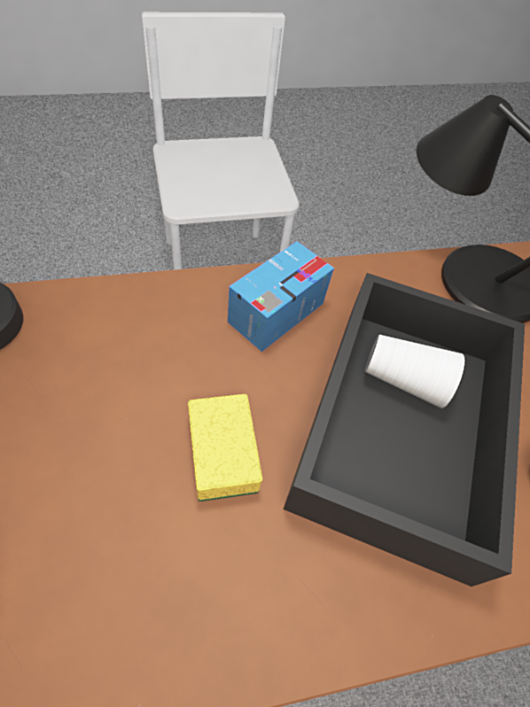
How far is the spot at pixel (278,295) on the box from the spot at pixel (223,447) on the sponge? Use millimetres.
197
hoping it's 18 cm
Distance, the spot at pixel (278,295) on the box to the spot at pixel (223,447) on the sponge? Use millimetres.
197
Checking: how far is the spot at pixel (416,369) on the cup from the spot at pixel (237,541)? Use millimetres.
274
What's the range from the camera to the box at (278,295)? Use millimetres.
566
